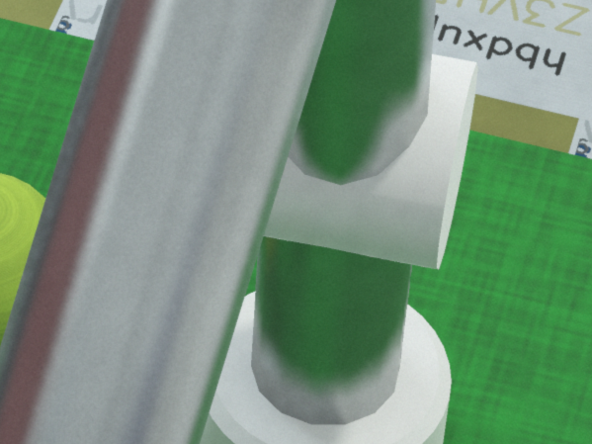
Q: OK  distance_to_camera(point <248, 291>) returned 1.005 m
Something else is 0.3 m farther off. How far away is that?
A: That would be 1.305 m.
